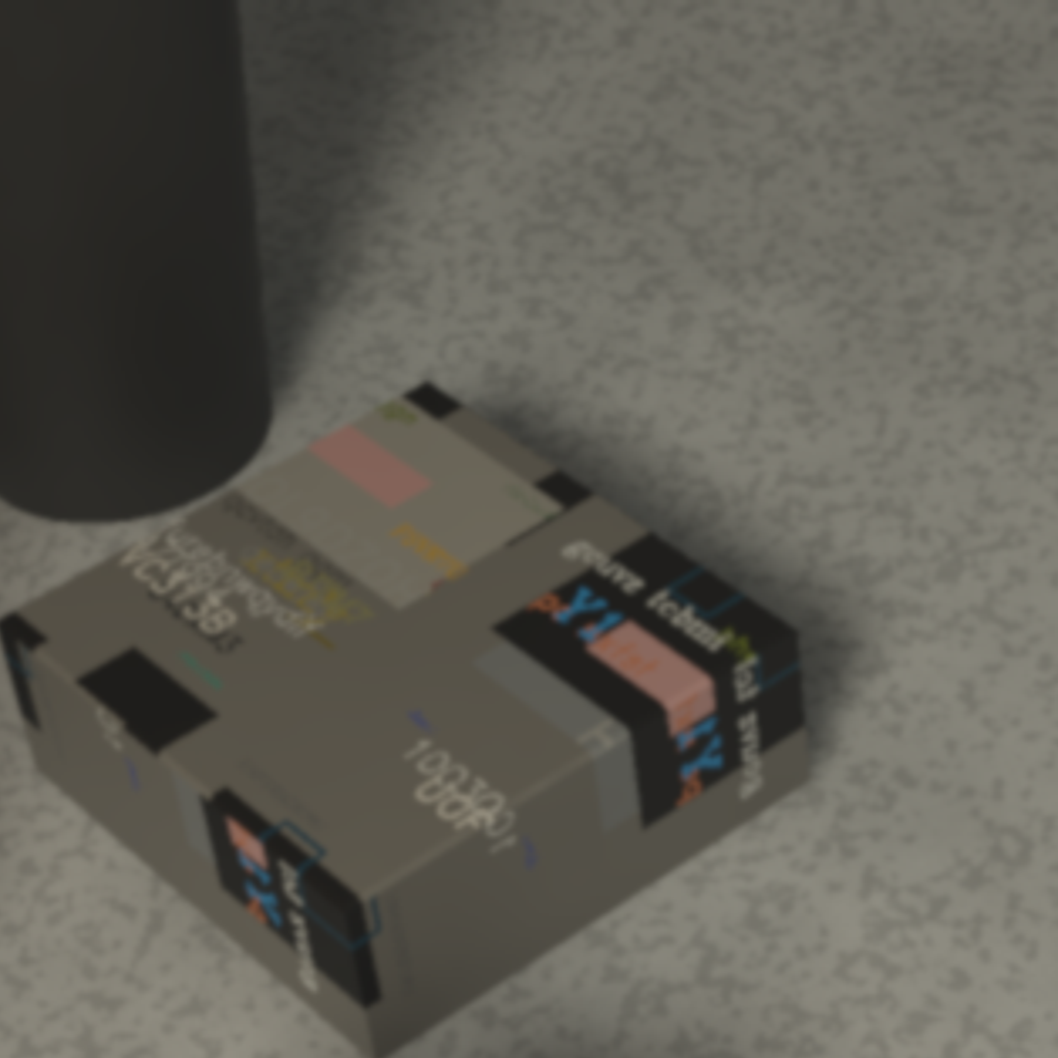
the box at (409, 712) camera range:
482 millimeters
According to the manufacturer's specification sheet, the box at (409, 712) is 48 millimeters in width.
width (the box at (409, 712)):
48 millimeters
